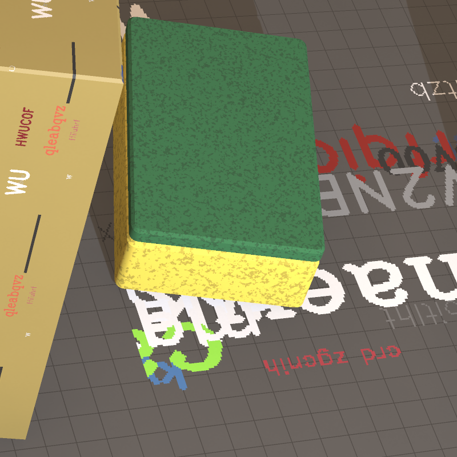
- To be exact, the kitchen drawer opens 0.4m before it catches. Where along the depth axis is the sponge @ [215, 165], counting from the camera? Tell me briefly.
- The depth of the sponge @ [215, 165] is 0.716m.
